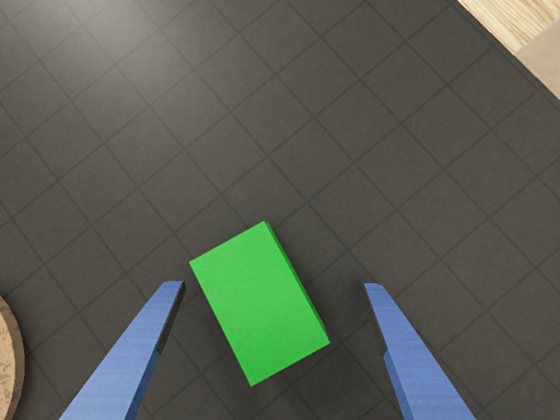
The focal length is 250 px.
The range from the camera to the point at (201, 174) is 115 millimetres.
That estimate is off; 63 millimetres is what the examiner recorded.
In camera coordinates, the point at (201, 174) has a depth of 63 millimetres.
